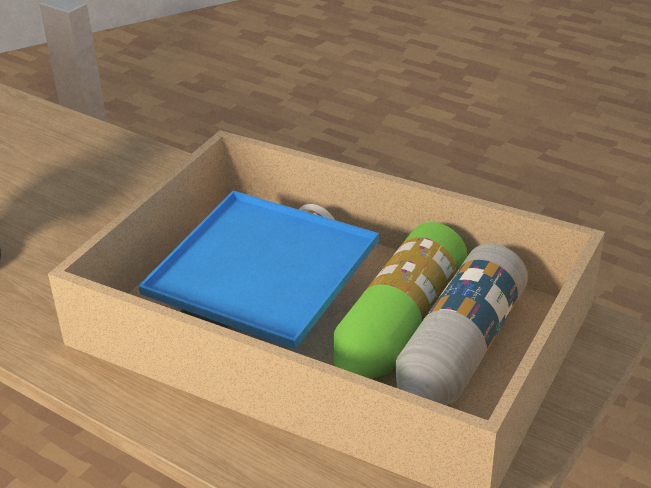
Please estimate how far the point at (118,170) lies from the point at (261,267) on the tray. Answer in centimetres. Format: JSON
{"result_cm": 46}
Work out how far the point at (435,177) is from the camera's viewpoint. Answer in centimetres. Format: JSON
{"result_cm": 332}
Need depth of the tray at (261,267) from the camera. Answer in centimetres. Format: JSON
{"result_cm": 139}
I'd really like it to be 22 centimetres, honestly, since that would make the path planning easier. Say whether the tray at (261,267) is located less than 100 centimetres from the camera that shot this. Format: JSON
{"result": false}
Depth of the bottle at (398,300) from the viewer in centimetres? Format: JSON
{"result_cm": 130}
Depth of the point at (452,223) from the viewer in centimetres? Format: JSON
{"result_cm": 145}
